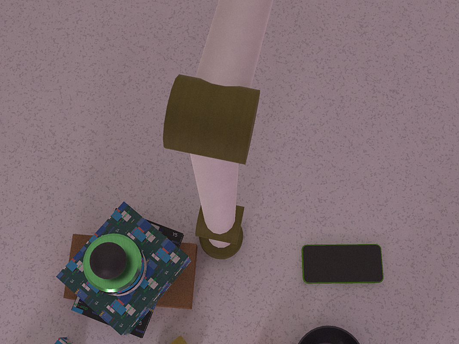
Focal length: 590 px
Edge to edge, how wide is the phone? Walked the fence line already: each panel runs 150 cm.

6.8 cm

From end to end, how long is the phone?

14.3 cm

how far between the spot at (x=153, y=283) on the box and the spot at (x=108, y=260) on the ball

13.2 cm

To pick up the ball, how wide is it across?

5 cm

